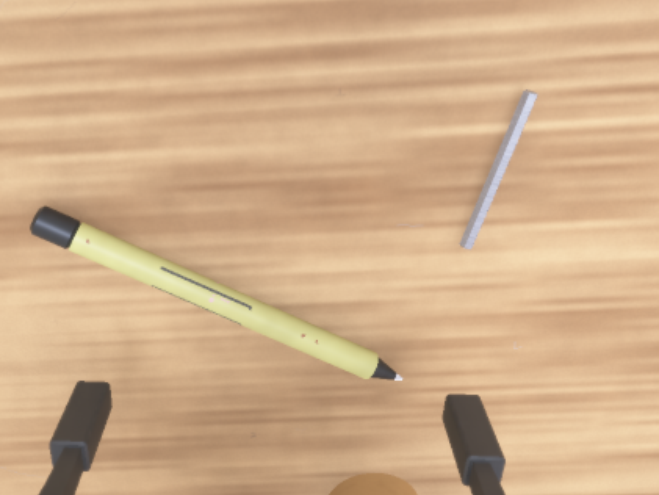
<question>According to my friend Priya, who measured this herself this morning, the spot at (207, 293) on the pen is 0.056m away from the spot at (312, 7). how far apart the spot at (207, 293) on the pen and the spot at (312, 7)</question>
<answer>Straight line: 0.056m.</answer>
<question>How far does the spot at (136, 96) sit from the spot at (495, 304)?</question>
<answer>It comes to 0.082m.</answer>
